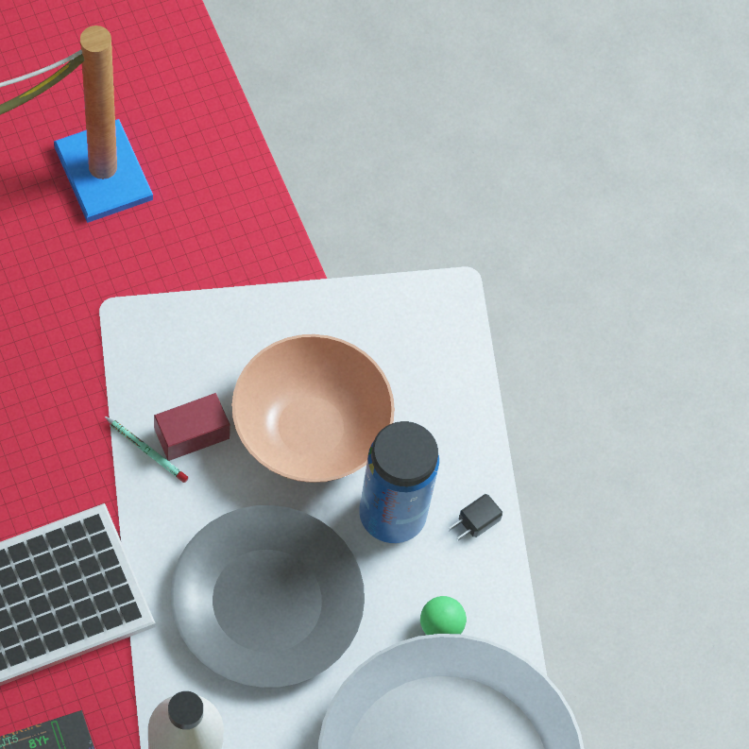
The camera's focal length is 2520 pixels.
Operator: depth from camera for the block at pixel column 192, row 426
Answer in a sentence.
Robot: The range from the camera to the block at pixel column 192, row 426 is 240 cm.
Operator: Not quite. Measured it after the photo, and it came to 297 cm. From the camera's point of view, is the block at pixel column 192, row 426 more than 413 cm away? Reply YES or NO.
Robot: NO
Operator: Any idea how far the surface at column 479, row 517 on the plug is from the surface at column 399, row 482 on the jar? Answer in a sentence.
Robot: The Euclidean distance from the surface at column 479, row 517 on the plug to the surface at column 399, row 482 on the jar measures 19 cm.
